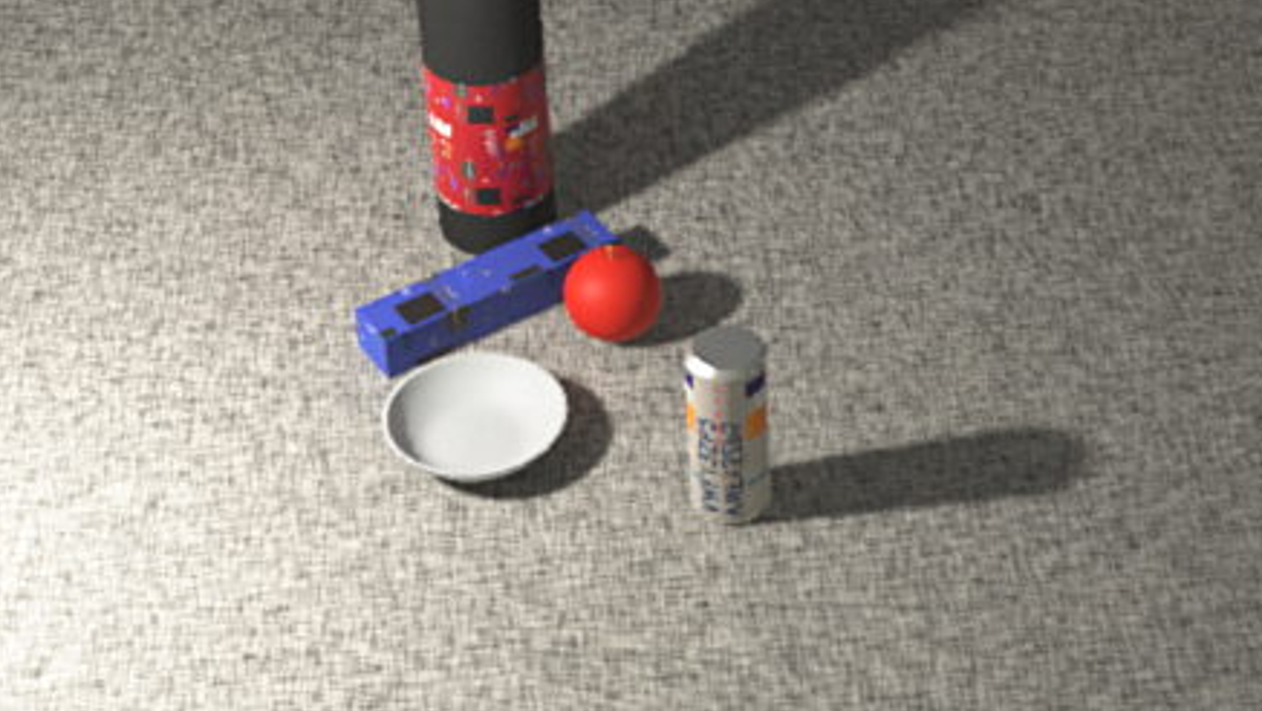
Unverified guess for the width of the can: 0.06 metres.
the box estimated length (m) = 0.2
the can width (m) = 0.05
